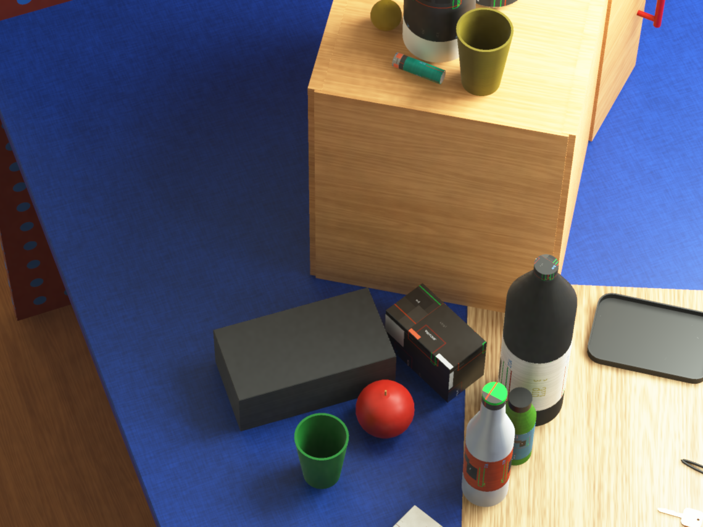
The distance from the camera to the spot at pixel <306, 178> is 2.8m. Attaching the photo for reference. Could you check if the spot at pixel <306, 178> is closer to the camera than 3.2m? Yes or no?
yes
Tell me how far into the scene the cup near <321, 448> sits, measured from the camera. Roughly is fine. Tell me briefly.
2.6m.
